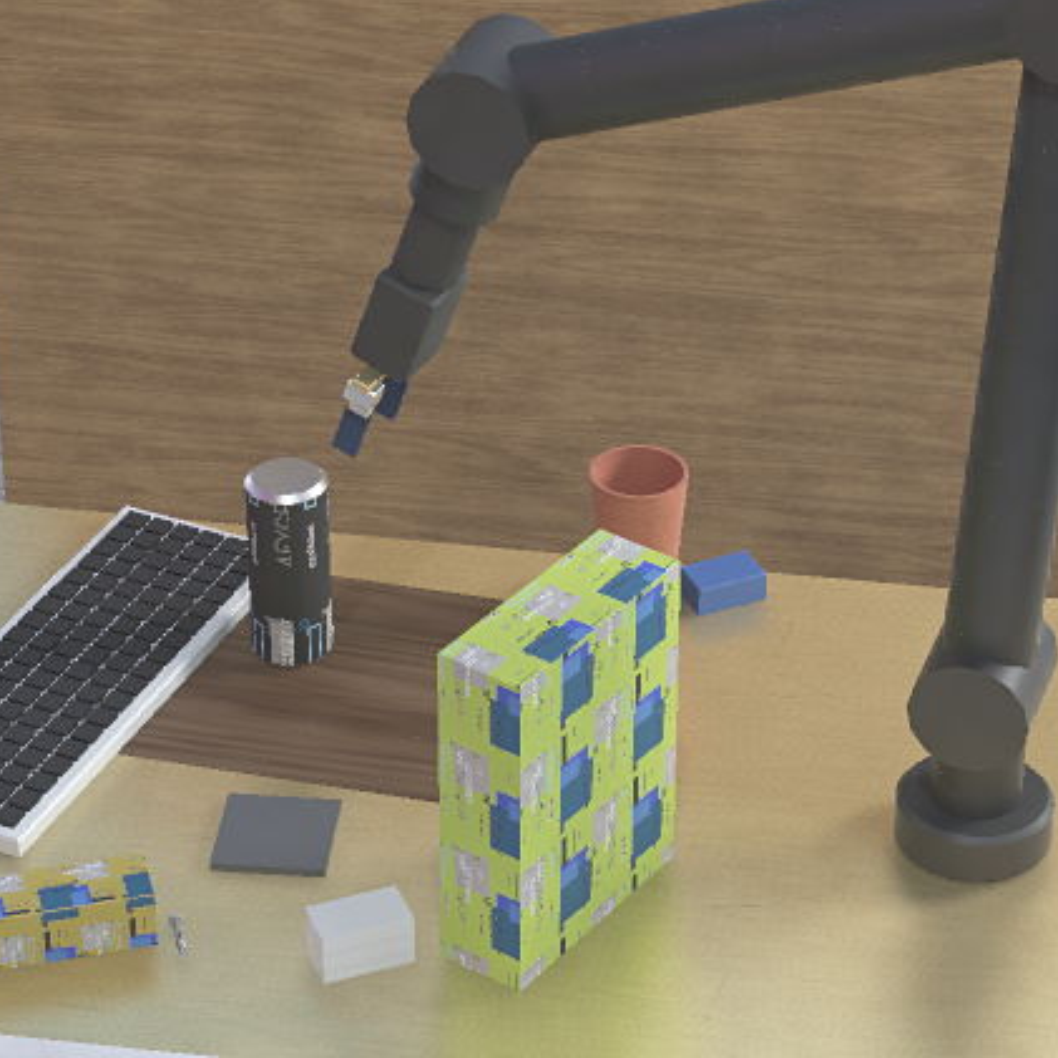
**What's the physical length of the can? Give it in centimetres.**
~14 cm

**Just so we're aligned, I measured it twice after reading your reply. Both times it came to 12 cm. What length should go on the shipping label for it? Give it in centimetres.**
12 cm

